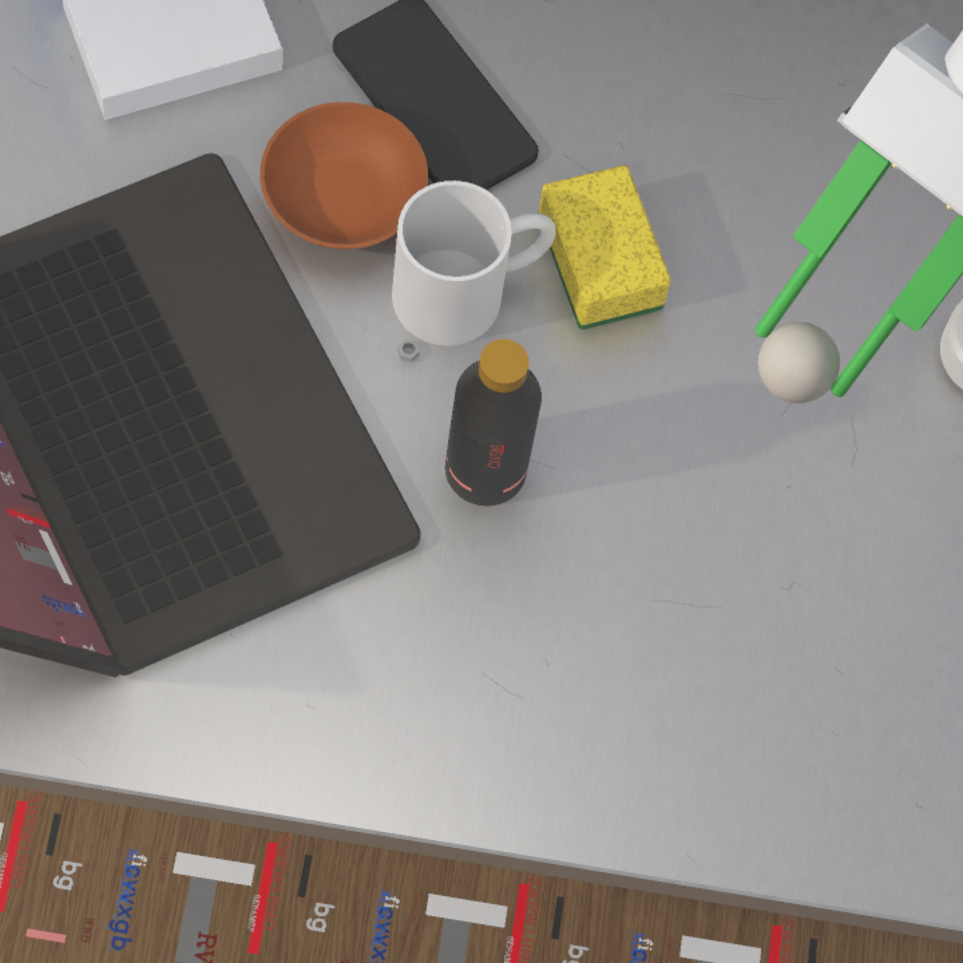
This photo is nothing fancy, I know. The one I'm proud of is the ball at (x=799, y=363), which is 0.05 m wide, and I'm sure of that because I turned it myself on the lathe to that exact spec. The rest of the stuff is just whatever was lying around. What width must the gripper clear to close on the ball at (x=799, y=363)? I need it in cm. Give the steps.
Real size ≈ 5.0 cm, as given
There's nothing to calculate: the width is 5.0 cm.
